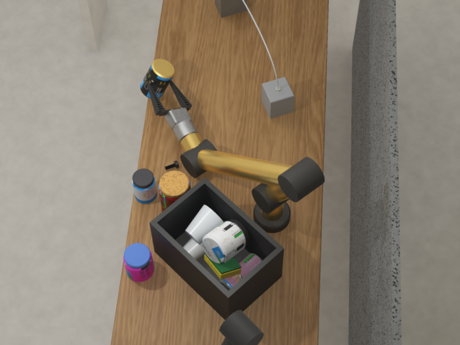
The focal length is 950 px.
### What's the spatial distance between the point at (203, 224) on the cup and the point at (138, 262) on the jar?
20cm.

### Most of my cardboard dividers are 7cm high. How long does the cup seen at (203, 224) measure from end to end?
9cm.

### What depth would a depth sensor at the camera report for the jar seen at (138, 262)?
251cm.

